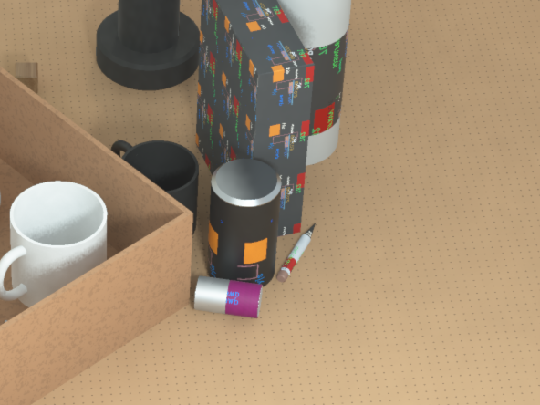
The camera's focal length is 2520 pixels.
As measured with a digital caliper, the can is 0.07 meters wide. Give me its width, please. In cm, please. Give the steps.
Physical span ≈ 7.0 cm (as stated)
No estimate is needed, so the answer is 7.0 cm.
